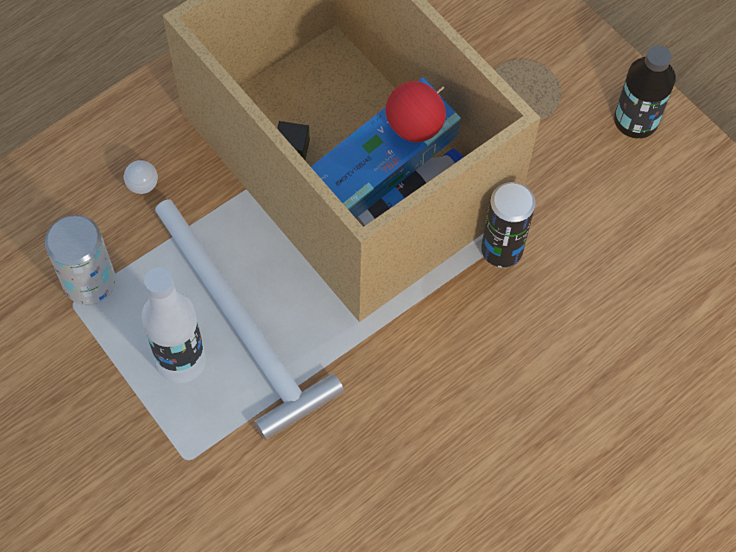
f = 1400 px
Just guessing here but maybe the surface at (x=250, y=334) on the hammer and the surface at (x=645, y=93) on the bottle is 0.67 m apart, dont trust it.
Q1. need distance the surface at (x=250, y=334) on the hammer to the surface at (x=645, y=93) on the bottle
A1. approx. 0.58 m

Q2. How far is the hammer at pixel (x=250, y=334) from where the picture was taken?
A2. approx. 1.69 m

